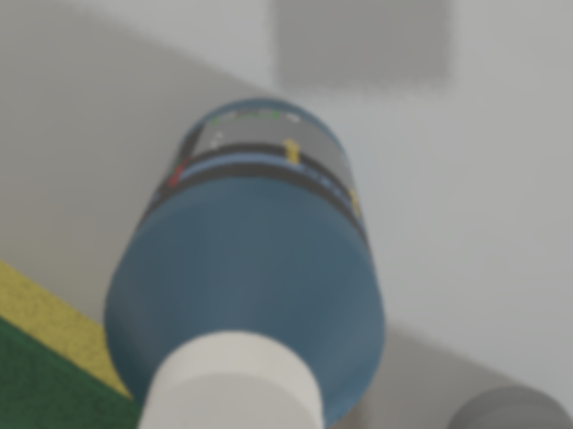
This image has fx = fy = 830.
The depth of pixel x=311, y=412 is 12.9cm.
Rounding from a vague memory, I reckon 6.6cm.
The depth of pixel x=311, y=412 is 12.9cm.
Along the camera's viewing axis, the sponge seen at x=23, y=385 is 24.6cm out.
